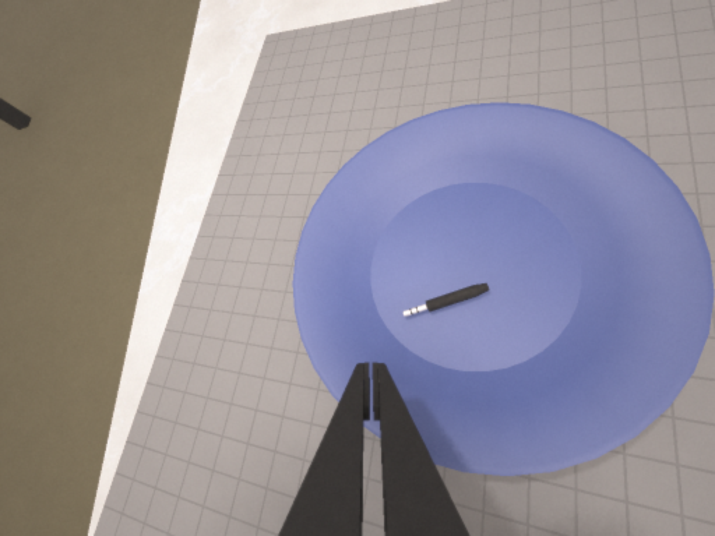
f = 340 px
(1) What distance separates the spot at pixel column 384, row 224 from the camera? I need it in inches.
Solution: approximately 8.6 in
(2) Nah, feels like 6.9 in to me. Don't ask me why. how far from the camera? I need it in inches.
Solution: approximately 8.6 in
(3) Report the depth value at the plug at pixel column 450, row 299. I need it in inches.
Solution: approximately 7.3 in
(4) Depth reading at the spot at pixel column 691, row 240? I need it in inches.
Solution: approximately 5.9 in
